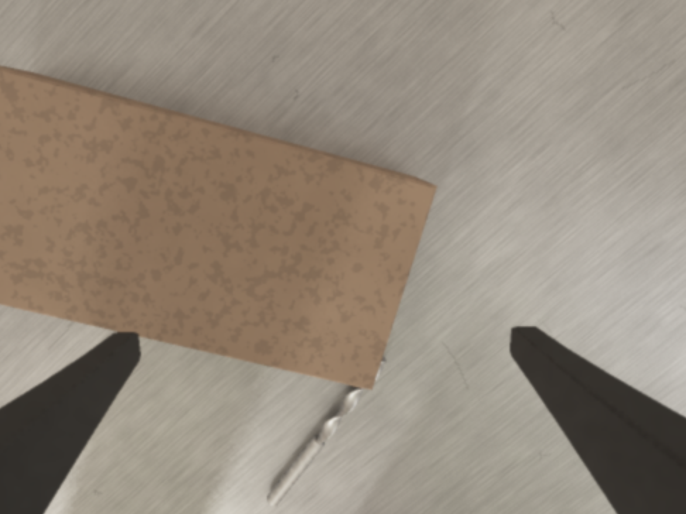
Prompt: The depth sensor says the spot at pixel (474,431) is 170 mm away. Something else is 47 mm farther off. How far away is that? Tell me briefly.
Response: It works out to 217 mm.

